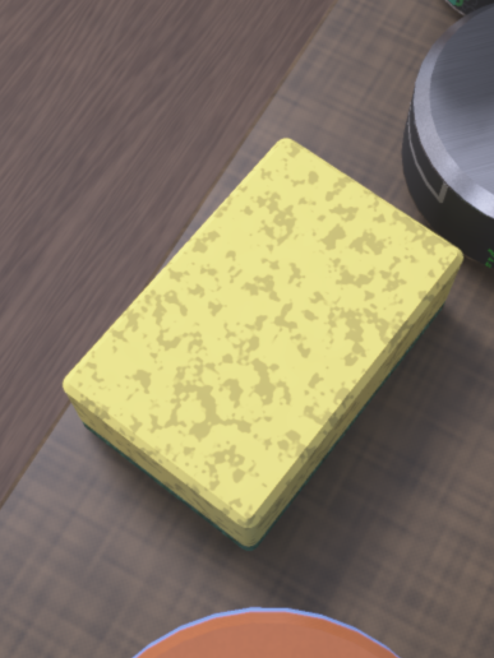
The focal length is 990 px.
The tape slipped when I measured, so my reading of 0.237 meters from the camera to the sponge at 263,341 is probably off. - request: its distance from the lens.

The depth is 0.263 meters.

